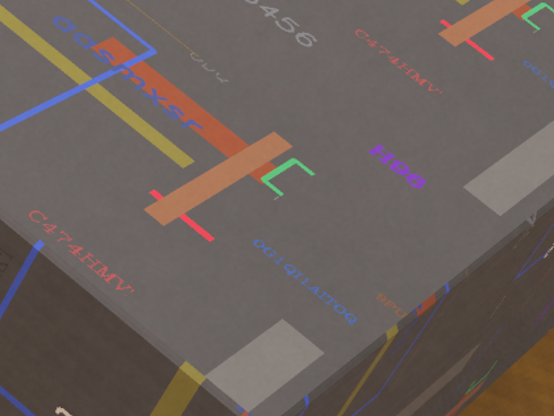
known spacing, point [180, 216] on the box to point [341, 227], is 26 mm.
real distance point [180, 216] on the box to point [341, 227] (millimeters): 26
